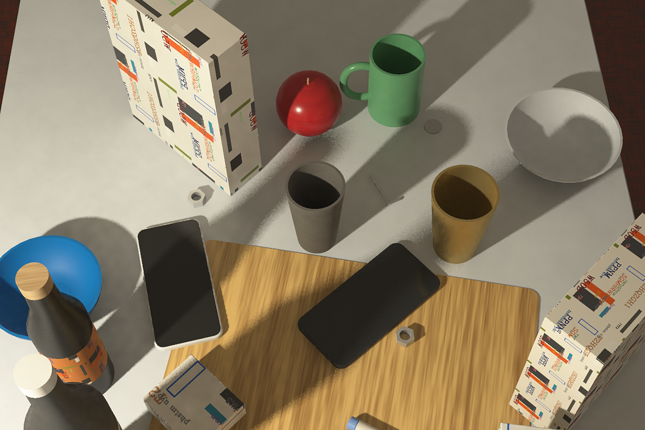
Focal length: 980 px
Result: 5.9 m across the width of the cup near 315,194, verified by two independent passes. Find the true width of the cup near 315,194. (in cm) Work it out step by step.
5.9 m can't be right, so I'll go by the picture.
Depth ≈ 107.5 cm
Edge pixels: (288, 202), (340, 211)
Size in pixels = √((340 - 288)² + (211 - 202)²) = 53 px
Real size = depth · size in pixels / focal length = 107.5 · 53 / 980 = 5.8 cm
